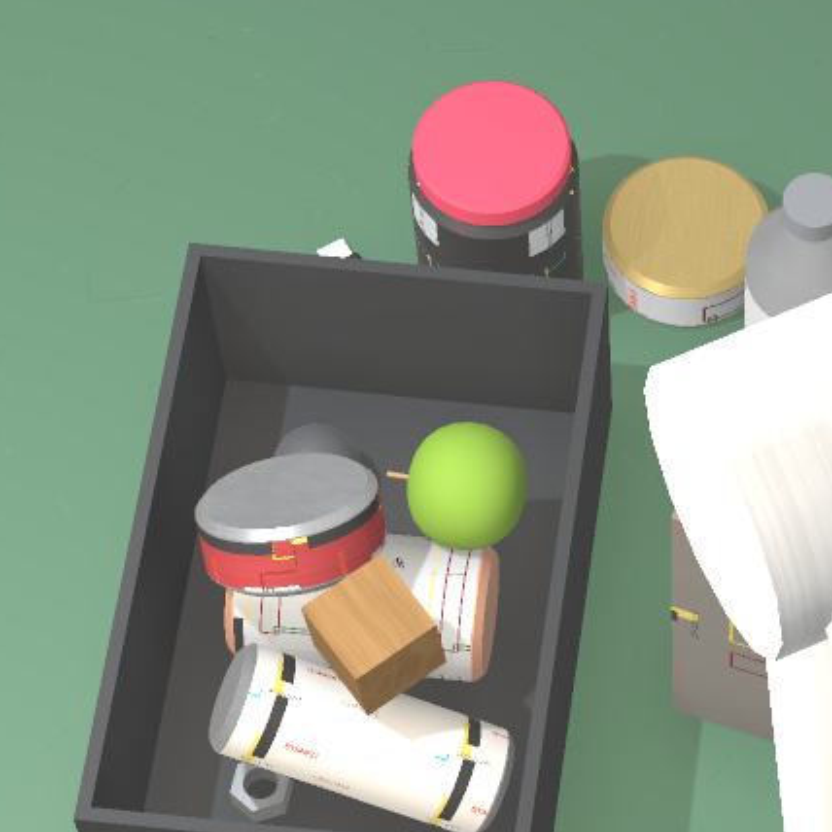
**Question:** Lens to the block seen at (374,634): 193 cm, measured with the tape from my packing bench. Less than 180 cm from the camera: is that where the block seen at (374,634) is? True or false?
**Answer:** False

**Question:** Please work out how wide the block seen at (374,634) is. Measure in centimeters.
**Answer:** 5

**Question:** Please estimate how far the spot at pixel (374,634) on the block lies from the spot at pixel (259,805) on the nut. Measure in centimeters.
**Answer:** 14

